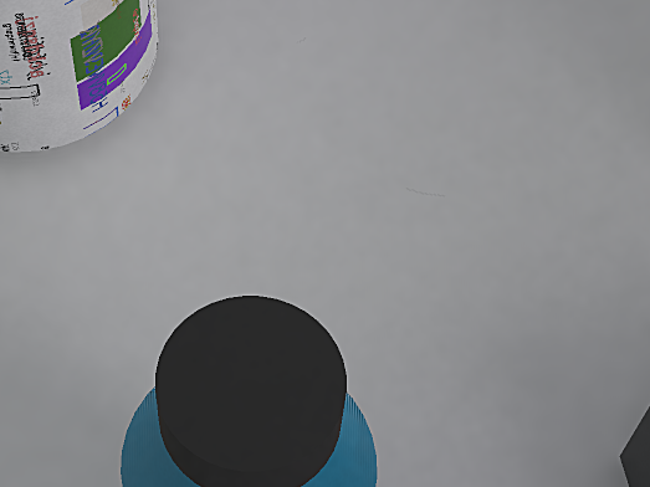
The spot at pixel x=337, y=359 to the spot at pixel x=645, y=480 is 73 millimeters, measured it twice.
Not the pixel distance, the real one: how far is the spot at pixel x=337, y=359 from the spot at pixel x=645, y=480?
73 millimeters

